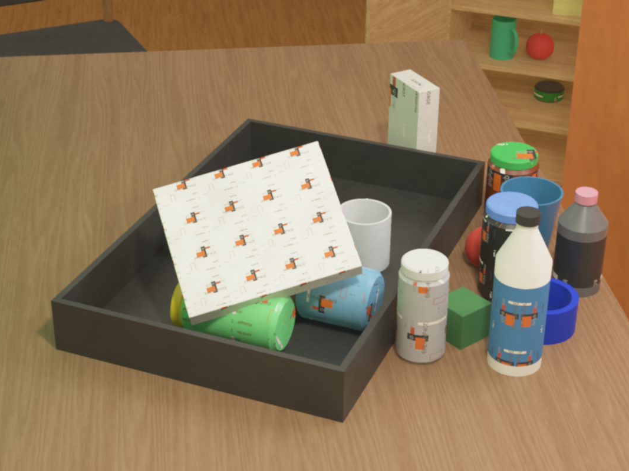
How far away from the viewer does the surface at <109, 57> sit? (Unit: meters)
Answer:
2.62
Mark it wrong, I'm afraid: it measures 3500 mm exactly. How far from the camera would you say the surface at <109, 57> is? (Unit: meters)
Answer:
3.5
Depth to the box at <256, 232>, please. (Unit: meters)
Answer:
2.32
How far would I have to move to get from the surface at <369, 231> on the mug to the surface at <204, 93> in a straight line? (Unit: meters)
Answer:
0.93
